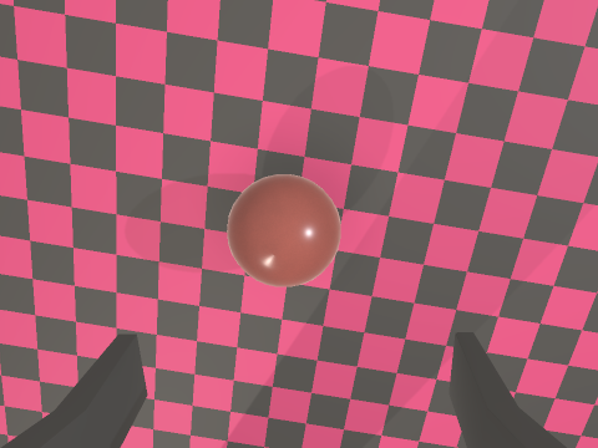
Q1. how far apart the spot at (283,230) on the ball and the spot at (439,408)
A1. 207 mm

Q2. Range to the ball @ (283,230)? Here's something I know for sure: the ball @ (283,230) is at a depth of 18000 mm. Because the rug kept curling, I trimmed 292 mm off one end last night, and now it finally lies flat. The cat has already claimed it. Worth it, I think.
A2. About 248 mm, going by the photo. Is 18000 mm a typo?

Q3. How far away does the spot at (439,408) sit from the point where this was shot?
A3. 353 mm

